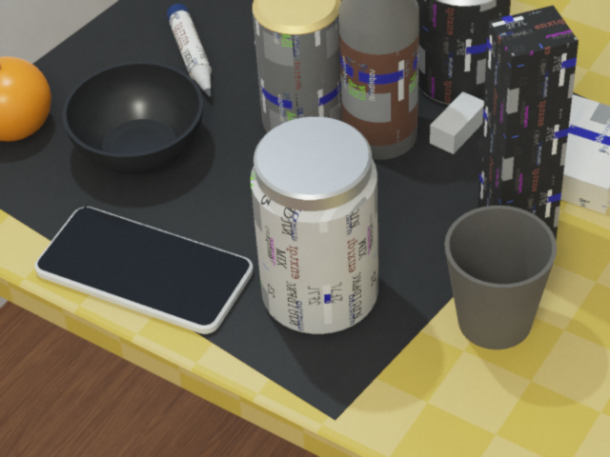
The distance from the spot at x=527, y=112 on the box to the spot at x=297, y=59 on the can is 20.1 cm.
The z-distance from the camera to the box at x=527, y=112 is 101.1 cm.
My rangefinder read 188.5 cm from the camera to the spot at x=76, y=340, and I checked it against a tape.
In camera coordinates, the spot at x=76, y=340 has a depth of 188.5 cm.
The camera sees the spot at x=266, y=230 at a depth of 101.2 cm.
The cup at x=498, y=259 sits 106.9 cm from the camera.
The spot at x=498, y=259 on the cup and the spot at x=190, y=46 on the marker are 34.9 cm apart.
